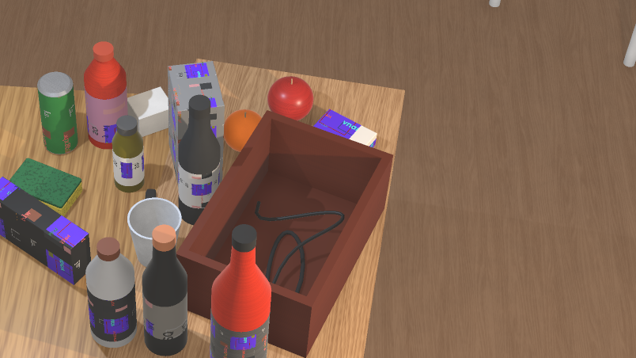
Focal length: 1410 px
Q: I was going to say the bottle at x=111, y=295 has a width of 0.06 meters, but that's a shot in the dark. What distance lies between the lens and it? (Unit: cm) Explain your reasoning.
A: Real size ≈ 6.4 cm
Endpoints: (87, 294), (135, 290)
Apparent size = sqrt((135 - 87)^2 + (294 - 290)^2) = 48 px
Distance = focal length * real size / apparent size = 1410 * 6.4 / 48 = 188.0 cm
